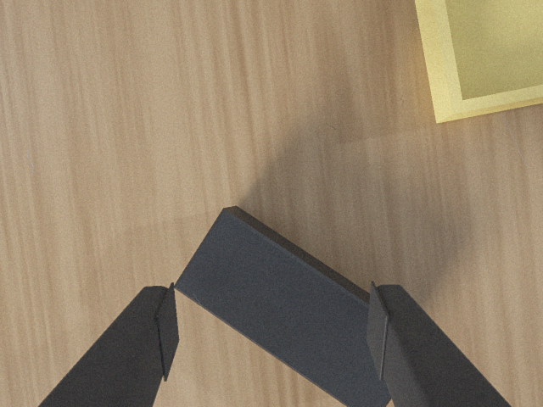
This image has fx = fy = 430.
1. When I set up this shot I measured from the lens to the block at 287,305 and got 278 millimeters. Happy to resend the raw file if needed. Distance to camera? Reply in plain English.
278 millimeters from the camera.
